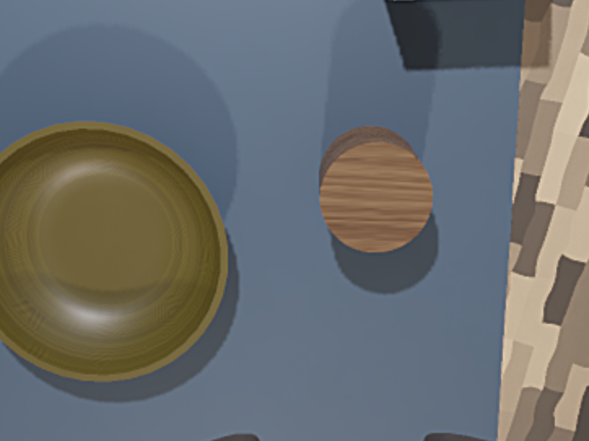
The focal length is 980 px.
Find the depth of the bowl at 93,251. 41.9 centimeters.
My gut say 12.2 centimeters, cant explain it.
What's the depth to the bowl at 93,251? 41.9 centimeters.
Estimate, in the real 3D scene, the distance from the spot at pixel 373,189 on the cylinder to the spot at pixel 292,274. 7.1 centimeters.
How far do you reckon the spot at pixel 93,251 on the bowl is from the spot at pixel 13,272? 3.5 centimeters.
